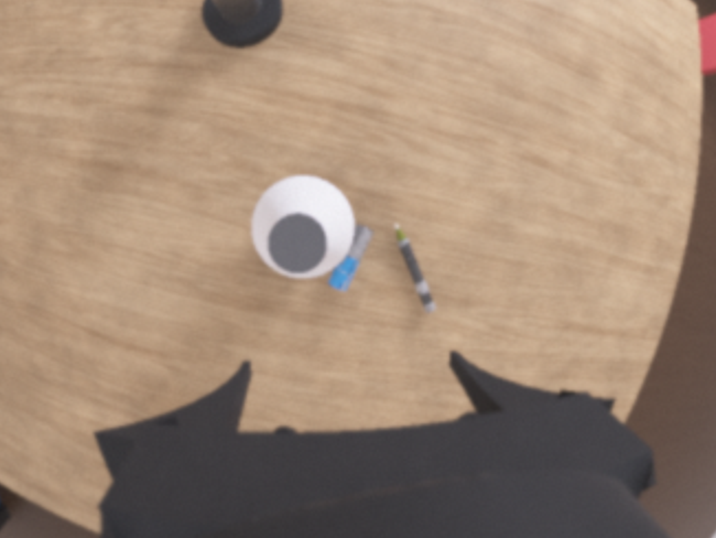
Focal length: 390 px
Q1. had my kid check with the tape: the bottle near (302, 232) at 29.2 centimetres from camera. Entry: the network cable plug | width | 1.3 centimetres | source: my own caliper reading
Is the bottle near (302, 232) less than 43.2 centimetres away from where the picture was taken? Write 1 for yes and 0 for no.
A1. 1

